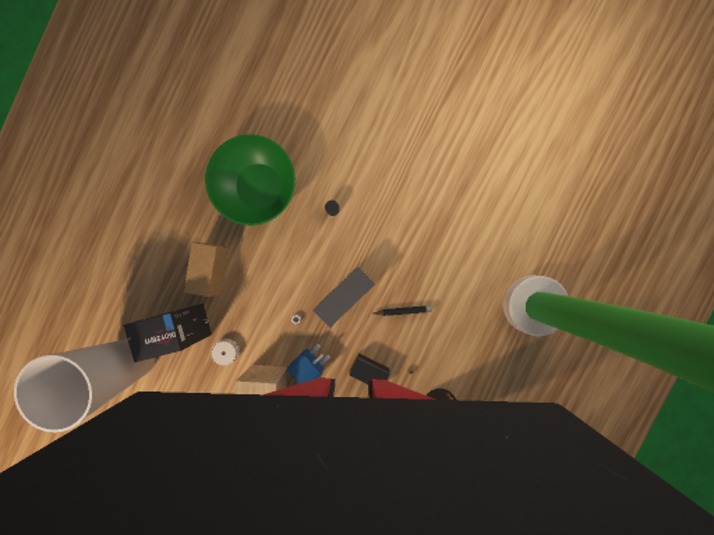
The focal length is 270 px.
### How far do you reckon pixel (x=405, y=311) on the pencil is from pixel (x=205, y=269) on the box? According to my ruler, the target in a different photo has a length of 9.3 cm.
29.4 cm.

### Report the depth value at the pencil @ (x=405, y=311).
40.7 cm.

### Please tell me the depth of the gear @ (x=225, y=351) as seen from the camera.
40.7 cm.

